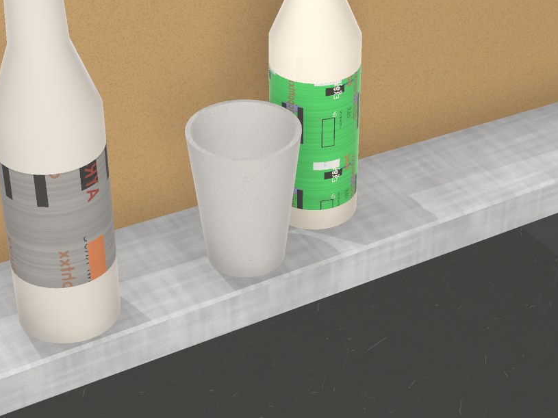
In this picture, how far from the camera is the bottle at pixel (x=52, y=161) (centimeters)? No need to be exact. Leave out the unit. 71
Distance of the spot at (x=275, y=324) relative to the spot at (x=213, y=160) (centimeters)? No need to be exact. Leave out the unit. 127
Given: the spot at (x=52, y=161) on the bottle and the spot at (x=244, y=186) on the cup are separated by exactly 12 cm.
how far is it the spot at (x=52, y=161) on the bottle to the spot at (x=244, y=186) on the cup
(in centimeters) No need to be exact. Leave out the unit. 12
